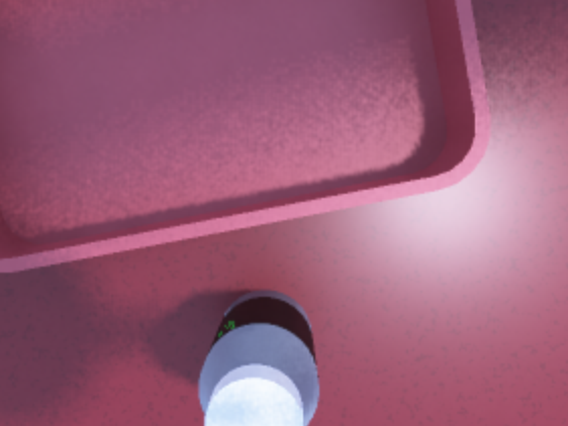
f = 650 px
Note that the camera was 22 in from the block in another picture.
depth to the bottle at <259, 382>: 8 in
